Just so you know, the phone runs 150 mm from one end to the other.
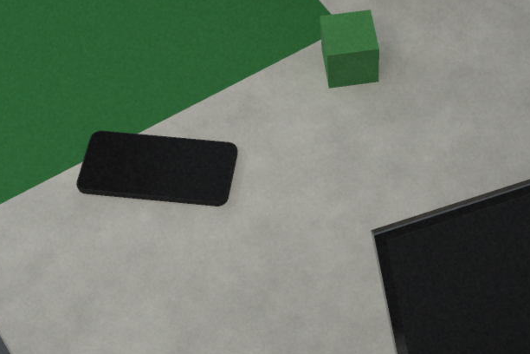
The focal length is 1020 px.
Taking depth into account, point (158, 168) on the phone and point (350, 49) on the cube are 225 mm apart.
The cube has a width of 57 mm.
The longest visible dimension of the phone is 150 mm.
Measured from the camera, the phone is 1002 mm away.
